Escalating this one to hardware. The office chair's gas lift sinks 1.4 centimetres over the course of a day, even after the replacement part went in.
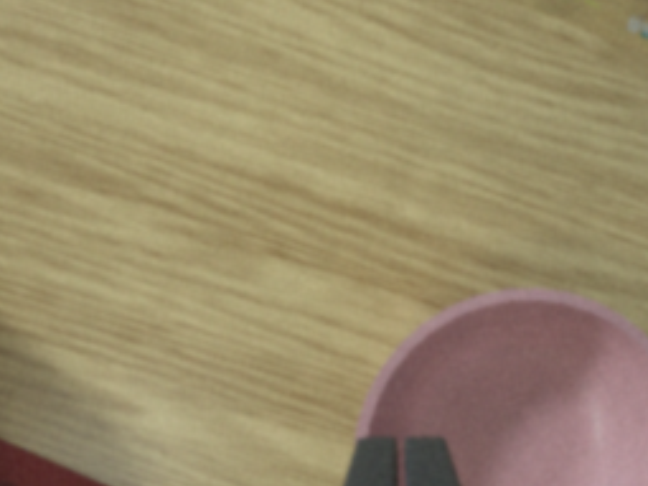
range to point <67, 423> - 21.6 centimetres.
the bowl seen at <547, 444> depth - 20.1 centimetres.
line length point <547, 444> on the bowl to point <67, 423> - 13.8 centimetres.
